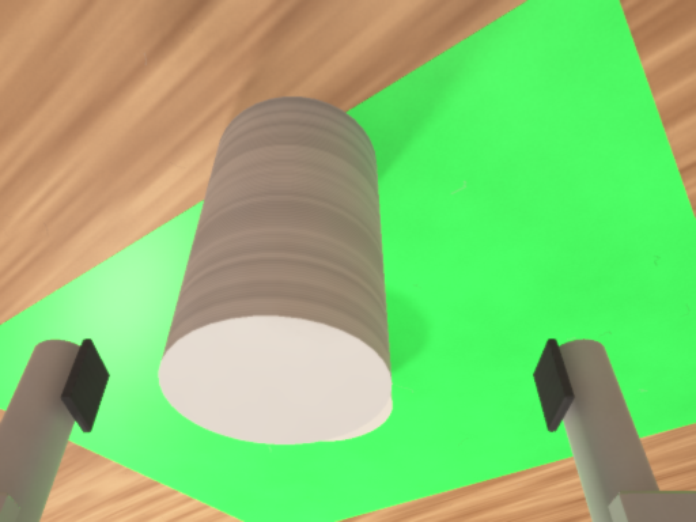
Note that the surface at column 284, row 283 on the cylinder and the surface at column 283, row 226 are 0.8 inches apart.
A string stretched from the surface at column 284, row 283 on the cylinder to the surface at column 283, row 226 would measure 0.8 inches.
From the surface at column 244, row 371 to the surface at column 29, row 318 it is 7.5 inches.
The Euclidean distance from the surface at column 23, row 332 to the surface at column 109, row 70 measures 6.5 inches.
